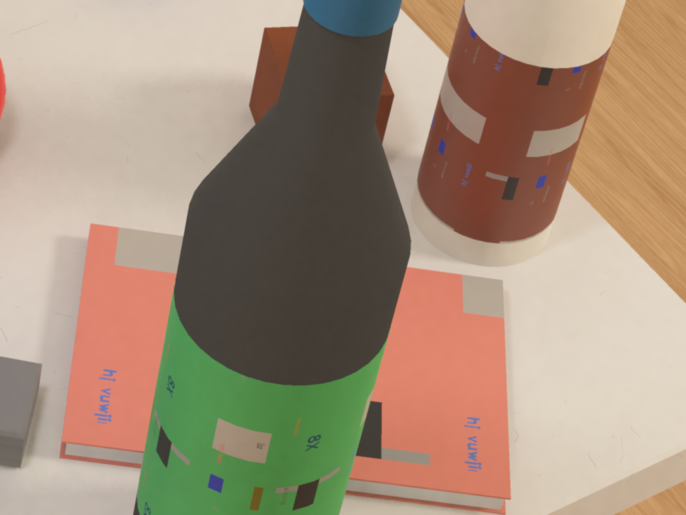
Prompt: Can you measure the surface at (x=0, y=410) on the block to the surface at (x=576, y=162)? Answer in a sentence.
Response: The distance from the surface at (x=0, y=410) on the block to the surface at (x=576, y=162) is 138.1 cm.

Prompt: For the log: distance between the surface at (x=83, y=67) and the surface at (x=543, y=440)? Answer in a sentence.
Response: From the surface at (x=83, y=67) to the surface at (x=543, y=440) it is 28.6 cm.

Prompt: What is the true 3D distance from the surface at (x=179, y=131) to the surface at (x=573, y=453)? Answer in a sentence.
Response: Going straight from the surface at (x=179, y=131) to the surface at (x=573, y=453) covers 24.1 cm.

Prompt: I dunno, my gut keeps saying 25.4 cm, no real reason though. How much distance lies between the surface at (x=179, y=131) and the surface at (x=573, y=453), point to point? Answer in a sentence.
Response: The direct distance between the surface at (x=179, y=131) and the surface at (x=573, y=453) works out to 24.1 cm.

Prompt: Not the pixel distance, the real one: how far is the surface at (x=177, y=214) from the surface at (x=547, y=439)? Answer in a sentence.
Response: A string stretched from the surface at (x=177, y=214) to the surface at (x=547, y=439) would measure 19.3 cm.

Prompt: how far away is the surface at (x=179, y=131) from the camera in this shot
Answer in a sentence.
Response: The distance from the camera to the surface at (x=179, y=131) is 112.4 cm.

